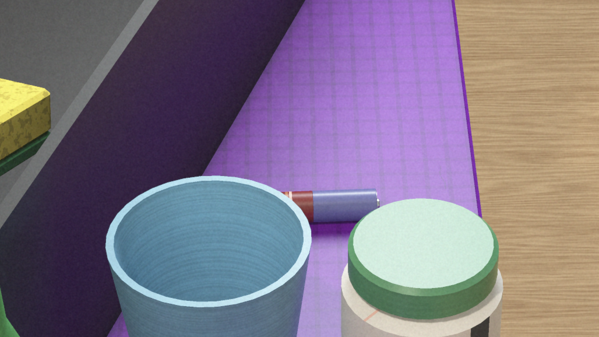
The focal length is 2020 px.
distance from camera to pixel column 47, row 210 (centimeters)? 76.7 cm
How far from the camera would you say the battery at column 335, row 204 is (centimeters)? 90.7 cm
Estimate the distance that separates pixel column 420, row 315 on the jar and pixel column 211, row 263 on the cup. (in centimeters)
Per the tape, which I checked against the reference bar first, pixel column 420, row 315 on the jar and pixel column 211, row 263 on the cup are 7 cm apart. 7 cm
